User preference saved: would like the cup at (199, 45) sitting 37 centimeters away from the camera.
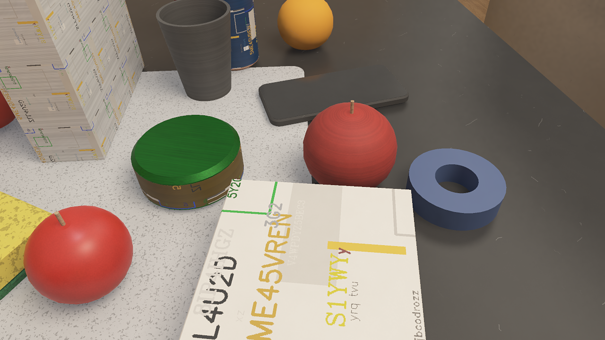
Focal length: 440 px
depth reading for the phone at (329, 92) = 44.2 centimeters
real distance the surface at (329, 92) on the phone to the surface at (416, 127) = 9.3 centimeters
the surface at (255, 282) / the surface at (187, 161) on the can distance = 12.7 centimeters
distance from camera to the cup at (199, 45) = 40.1 centimeters
